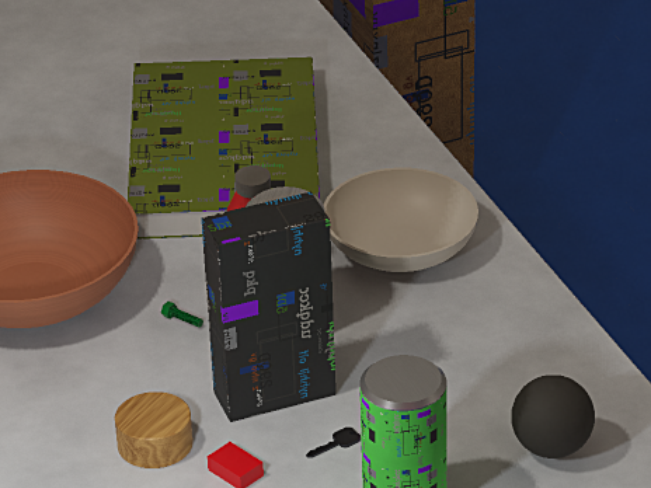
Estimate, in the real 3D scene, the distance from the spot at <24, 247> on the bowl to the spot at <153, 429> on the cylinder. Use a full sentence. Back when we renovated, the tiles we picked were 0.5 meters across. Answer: Taking depth into account, the spot at <24, 247> on the bowl and the spot at <153, 429> on the cylinder are 0.31 meters apart.
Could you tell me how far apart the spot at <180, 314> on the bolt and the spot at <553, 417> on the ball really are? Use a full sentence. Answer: The Euclidean distance from the spot at <180, 314> on the bolt to the spot at <553, 417> on the ball measures 0.37 meters.
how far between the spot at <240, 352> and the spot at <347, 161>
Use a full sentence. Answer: The vector from the spot at <240, 352> to the spot at <347, 161> has a length of 0.39 meters.
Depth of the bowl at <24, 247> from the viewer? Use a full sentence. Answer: The camera is separated from the bowl at <24, 247> by 2.33 meters.
